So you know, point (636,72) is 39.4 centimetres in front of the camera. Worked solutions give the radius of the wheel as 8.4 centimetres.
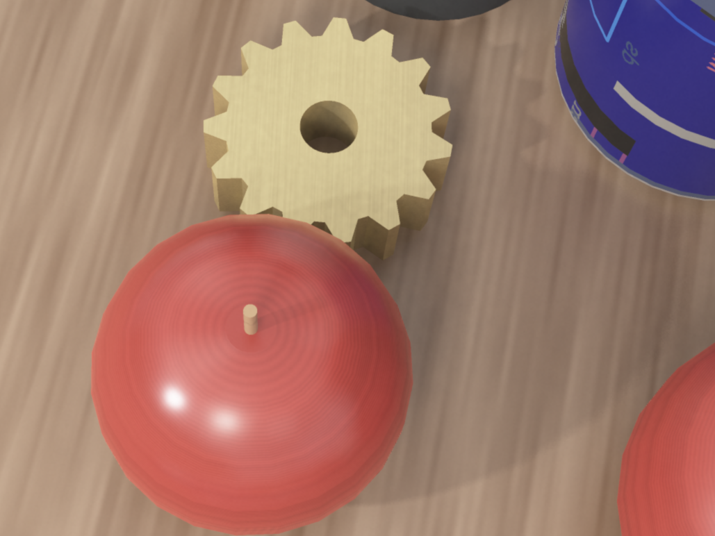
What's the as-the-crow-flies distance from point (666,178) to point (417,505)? Taking depth into account, point (666,178) and point (417,505) are 12.2 centimetres apart.
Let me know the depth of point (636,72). The camera depth at point (636,72) is 39.4 centimetres.
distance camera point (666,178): Point (666,178) has a depth from the camera of 43 centimetres.
